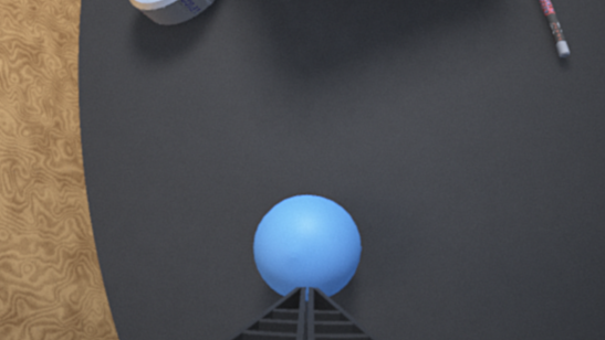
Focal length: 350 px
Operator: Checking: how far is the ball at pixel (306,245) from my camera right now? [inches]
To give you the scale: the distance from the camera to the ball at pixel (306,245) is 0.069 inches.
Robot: 0.069 inches can't be right. It looks like about 6.1 inches.
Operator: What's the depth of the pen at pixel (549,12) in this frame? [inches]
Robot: About 7.1 inches
